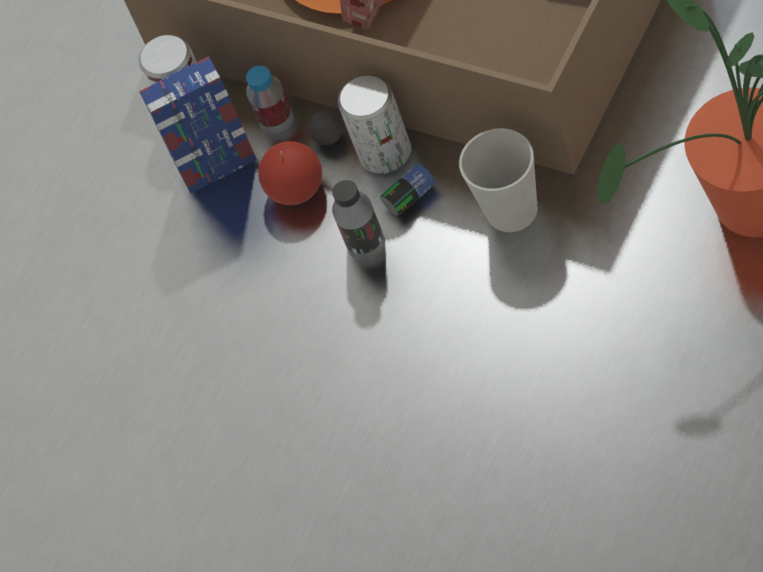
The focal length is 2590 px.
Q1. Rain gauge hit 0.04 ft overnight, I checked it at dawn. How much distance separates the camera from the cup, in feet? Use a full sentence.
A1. The distance between the lens and the cup is 10.1 ft.

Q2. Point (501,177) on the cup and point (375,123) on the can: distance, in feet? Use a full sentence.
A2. The vector from point (501,177) on the cup to point (375,123) on the can has a length of 0.5 ft.

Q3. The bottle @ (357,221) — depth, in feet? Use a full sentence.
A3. Seen from the camera, the bottle @ (357,221) lies at a depth of 9.9 ft.

